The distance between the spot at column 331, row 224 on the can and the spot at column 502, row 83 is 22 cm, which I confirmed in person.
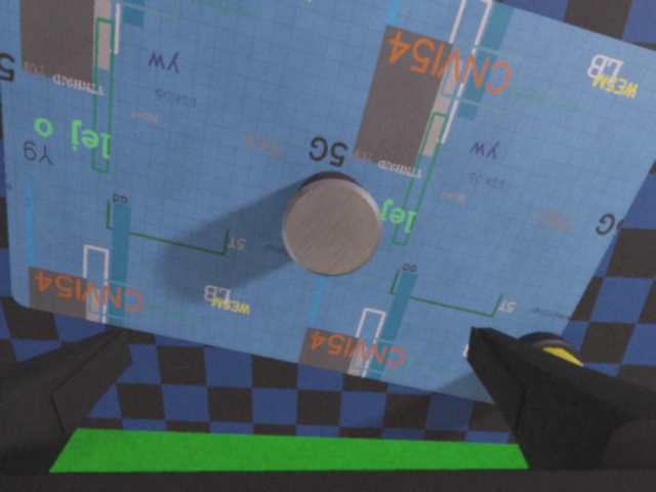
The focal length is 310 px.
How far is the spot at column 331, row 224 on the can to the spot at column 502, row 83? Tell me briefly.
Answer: The stated value is 22 cm.
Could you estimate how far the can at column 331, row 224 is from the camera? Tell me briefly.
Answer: It's 21.4 cm away.
